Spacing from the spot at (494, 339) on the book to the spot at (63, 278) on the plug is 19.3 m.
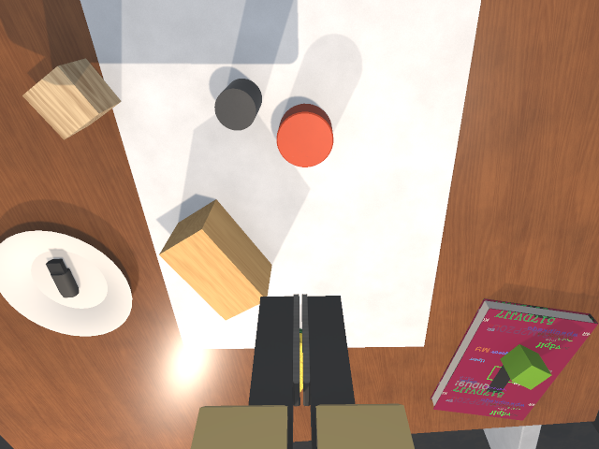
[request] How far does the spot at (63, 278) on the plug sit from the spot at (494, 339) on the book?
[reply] That 19.3 m doesn't fit this picture. I'd estimate 19.3 inches.
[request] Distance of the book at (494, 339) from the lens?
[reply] It's about 17.5 inches away.
